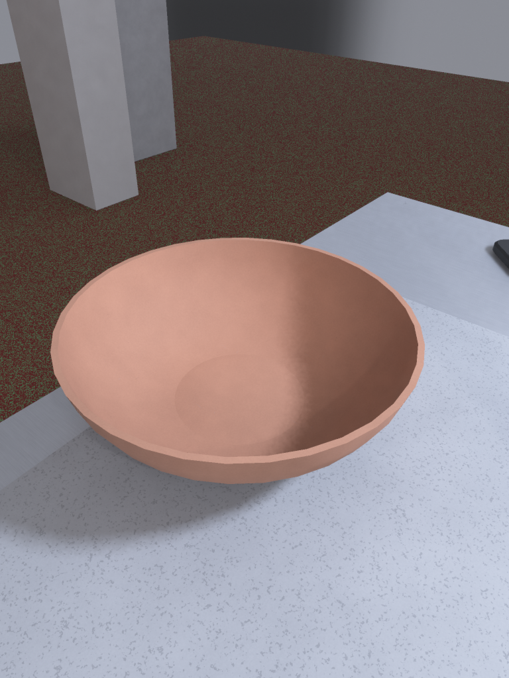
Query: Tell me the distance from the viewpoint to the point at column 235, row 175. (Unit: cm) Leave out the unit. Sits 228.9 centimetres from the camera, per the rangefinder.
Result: 228.9
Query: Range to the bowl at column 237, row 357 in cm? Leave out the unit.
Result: 30.3
